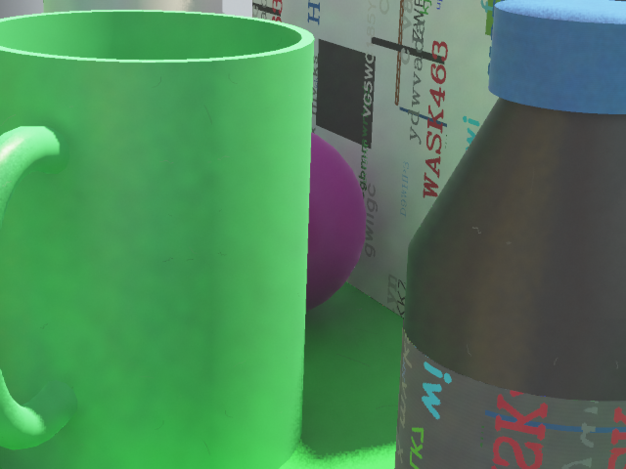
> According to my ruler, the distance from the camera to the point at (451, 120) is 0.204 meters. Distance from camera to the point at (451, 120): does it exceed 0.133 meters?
yes
